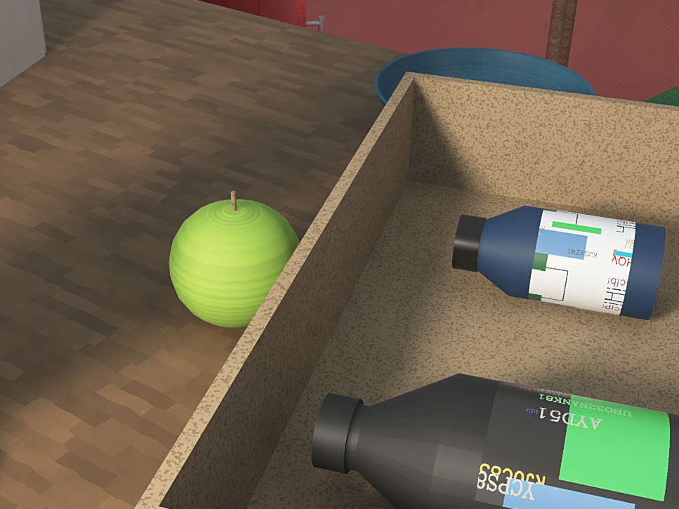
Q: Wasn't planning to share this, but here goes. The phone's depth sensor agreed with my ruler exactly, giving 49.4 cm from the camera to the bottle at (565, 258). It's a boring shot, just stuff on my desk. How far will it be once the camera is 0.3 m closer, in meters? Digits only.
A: 0.194
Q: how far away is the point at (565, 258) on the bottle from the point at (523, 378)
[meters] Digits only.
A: 0.066
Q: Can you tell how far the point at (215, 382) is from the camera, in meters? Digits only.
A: 0.355
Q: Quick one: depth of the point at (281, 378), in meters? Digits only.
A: 0.419
